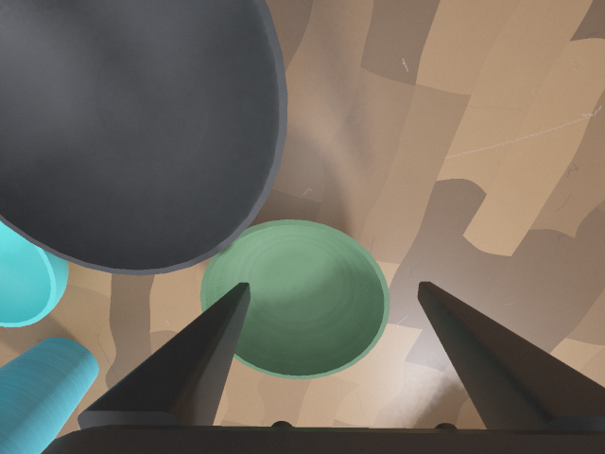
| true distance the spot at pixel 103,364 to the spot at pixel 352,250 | 21.7 cm |
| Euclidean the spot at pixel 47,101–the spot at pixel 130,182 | 5.3 cm |
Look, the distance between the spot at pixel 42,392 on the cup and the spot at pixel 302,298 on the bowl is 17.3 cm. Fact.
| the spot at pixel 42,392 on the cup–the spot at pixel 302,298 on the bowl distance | 17.3 cm |
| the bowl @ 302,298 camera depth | 18.3 cm |
